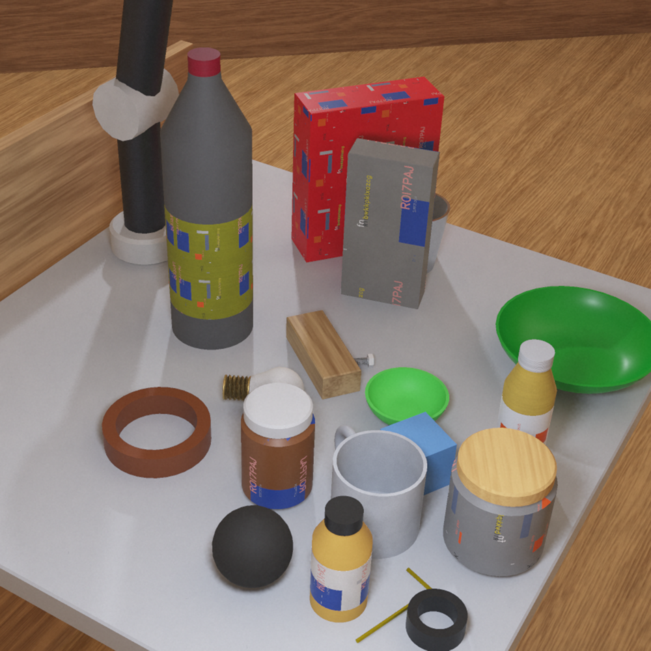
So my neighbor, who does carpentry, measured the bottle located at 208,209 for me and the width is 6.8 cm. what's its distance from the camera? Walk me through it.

Actual size ≈ 6.8 cm, as given
Edges: (164, 198), (251, 198)
Size in pixels = 251 - 164 = 87 px
Focal length ≈ 1110 px
Distance = focal length * actual size / size in pixels = 1110 * 6.8 / 87 = 86.8 cm
